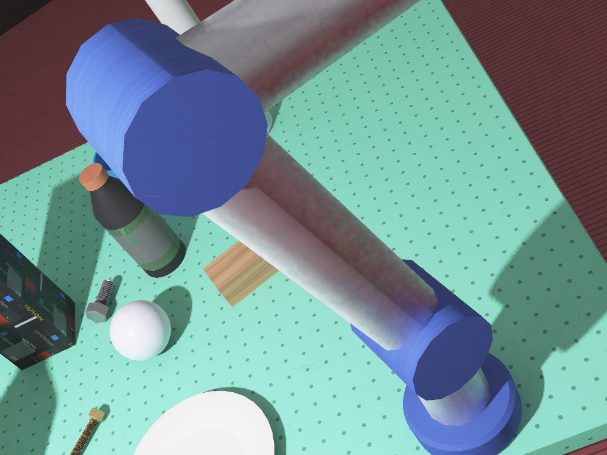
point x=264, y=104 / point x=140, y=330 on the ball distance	0.5 metres
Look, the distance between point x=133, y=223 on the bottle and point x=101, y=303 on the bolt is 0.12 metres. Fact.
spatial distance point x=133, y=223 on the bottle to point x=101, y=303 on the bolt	0.12 metres
